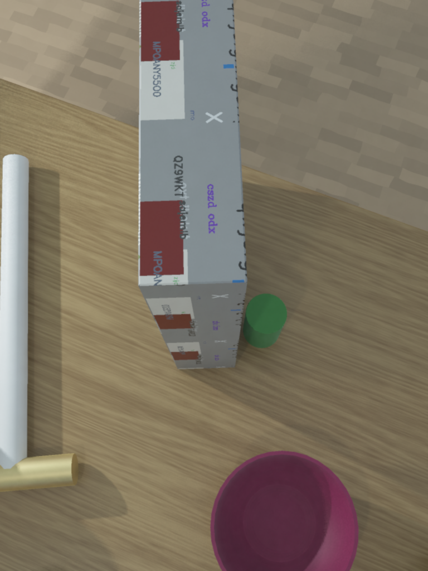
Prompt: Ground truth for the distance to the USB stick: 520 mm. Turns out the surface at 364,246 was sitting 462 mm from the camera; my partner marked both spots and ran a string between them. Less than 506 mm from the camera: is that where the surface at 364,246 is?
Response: Yep

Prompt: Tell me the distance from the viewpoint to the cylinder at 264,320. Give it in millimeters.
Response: 392 mm

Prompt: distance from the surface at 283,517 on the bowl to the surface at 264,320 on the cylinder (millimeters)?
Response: 136 mm

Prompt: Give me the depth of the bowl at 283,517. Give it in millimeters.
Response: 404 mm

